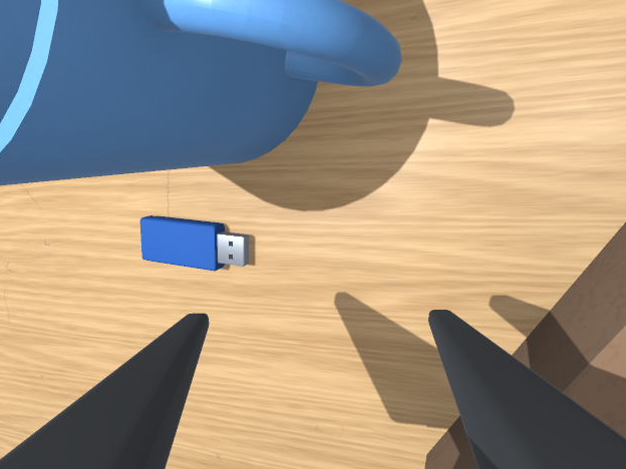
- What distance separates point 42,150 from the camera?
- 0.074 m
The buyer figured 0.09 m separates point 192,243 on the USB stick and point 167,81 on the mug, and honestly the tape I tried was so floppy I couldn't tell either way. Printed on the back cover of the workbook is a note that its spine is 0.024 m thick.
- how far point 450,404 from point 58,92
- 0.154 m
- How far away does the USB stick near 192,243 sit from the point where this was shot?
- 0.175 m
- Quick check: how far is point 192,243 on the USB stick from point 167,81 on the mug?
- 0.098 m
